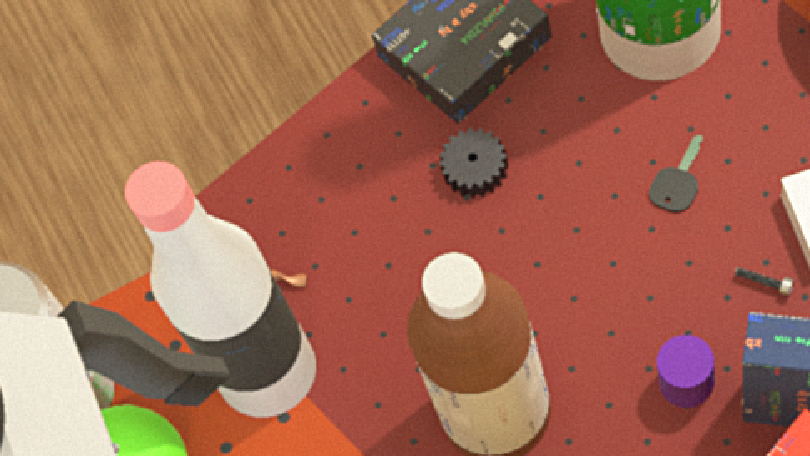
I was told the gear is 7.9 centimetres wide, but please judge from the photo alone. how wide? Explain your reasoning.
Distance ~ 115.6 cm
Endpoints: (442, 168), (506, 157)
Size in the image = sqrt((506 - 442)**2 + (168 - 157)**2) = 65 px
Focal length ~ 1900 px
Real size = distance * size in the image / focal length = 115.6 * 65 / 1900 = 4.0 cm
